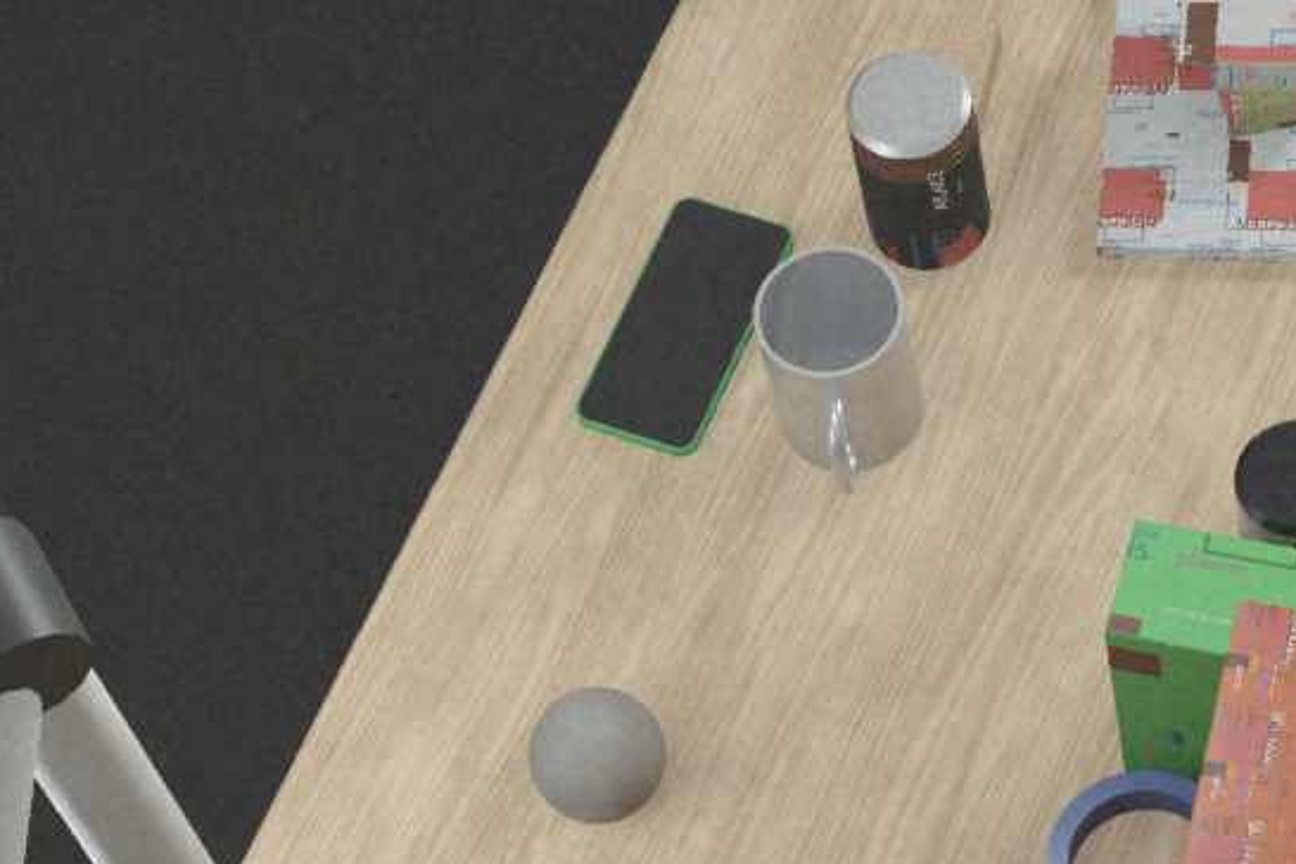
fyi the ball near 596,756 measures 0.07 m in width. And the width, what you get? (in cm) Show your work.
Physical span = 7.0 cm (from the question)
No estimate is needed, so the answer is 7.0 cm.
